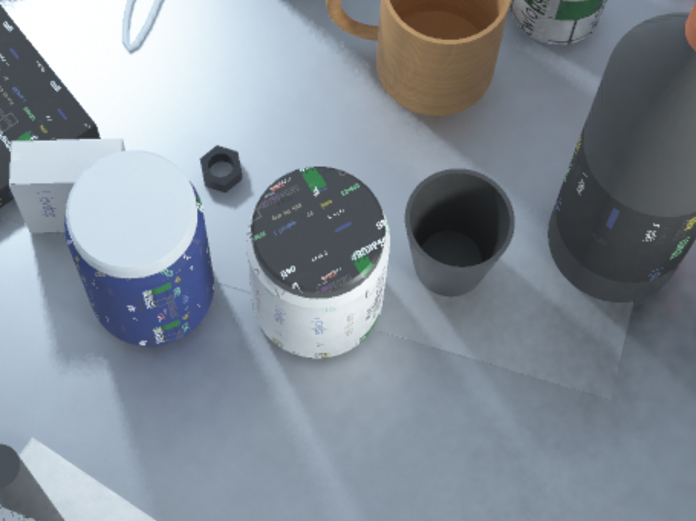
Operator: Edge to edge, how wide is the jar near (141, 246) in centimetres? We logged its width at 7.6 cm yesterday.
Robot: 7.6
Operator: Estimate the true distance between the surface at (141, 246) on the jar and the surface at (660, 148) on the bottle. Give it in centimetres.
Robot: 29
